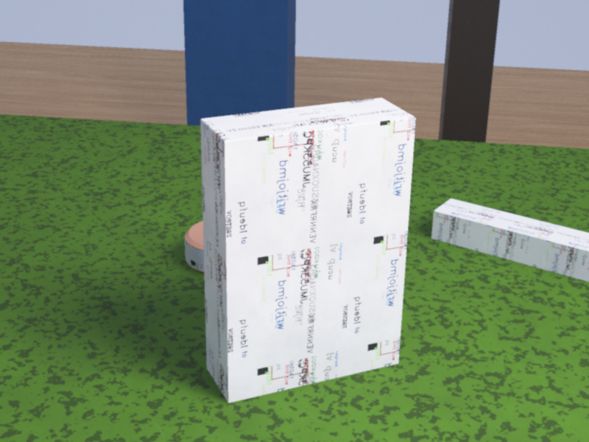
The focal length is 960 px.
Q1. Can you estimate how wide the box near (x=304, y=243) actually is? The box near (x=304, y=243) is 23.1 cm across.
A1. 23.1 cm

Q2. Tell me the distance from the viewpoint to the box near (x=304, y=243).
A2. 105.1 cm

